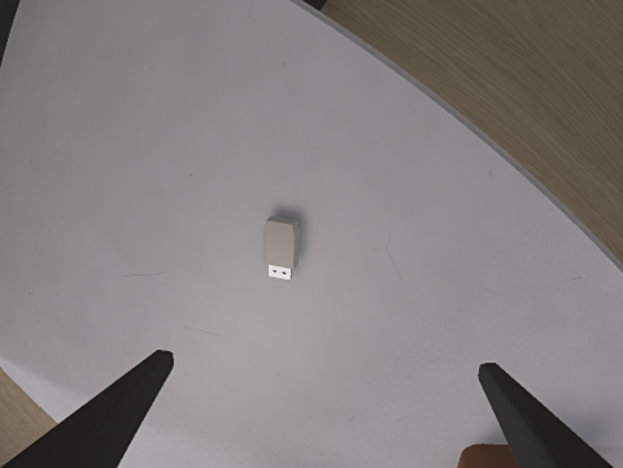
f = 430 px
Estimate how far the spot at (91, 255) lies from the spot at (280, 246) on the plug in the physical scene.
Around 0.17 m, point to point.
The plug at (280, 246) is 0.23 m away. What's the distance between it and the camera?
From what you told me, 0.23 m.
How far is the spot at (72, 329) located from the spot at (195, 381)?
I get 0.13 m.
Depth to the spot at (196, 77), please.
0.22 m from the camera.
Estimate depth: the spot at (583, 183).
It's 0.79 m away.
